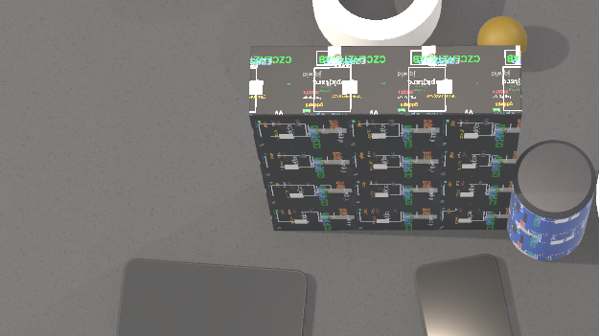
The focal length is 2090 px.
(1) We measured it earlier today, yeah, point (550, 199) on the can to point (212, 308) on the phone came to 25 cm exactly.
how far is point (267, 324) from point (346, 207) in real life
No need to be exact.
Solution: 10 cm
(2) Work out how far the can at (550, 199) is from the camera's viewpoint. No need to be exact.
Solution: 135 cm
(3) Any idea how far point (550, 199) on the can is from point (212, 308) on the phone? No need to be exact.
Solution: 25 cm
